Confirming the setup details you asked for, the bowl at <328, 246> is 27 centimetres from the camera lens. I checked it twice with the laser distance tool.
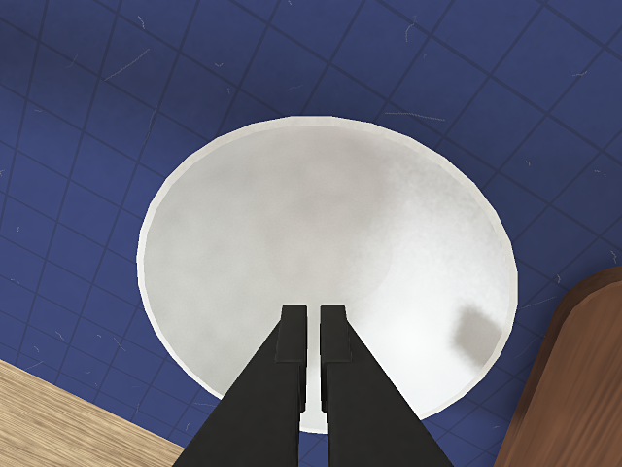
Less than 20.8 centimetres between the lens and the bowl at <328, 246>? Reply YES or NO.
NO
